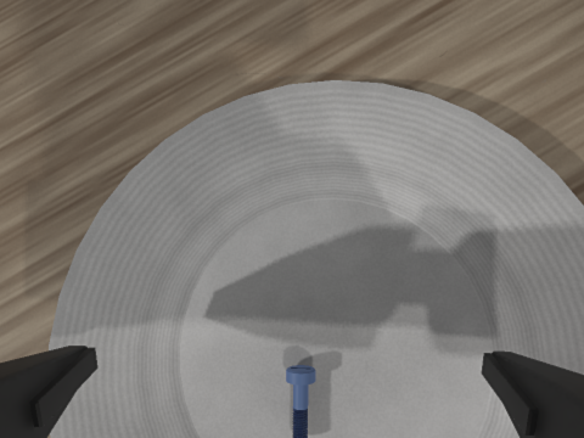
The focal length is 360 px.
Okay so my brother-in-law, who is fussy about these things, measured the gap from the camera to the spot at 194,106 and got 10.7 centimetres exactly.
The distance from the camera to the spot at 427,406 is 8.5 centimetres.
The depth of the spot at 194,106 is 10.7 centimetres.
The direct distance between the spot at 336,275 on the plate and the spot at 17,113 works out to 10.7 centimetres.
